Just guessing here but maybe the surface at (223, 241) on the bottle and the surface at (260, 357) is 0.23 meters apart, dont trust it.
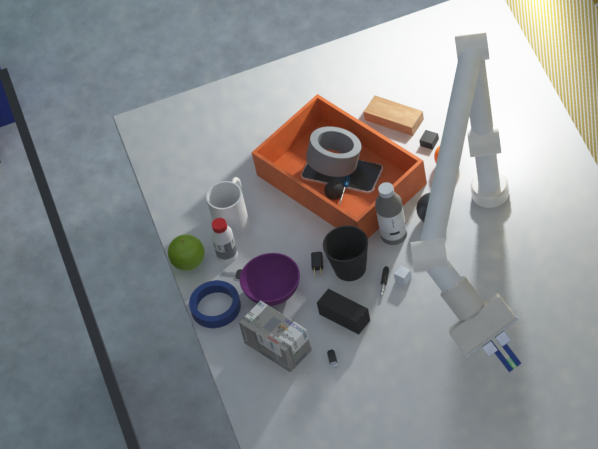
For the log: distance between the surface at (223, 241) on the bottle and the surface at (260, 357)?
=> 0.26 meters
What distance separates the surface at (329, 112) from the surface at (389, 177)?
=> 0.2 meters
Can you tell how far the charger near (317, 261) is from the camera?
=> 4.71 meters
